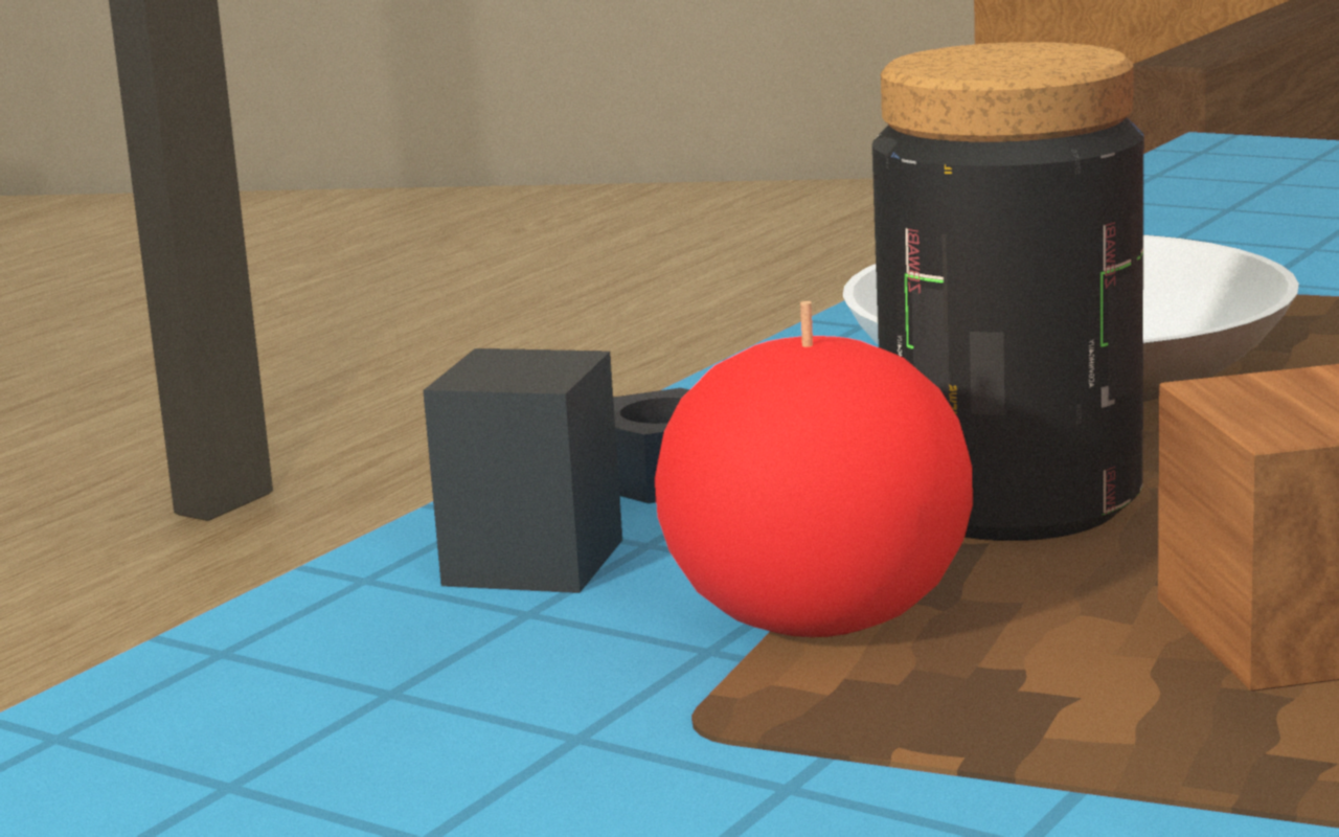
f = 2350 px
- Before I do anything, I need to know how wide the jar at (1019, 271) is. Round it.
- roughly 7 cm
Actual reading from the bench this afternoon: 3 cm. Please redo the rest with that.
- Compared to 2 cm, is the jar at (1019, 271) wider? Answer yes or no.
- yes
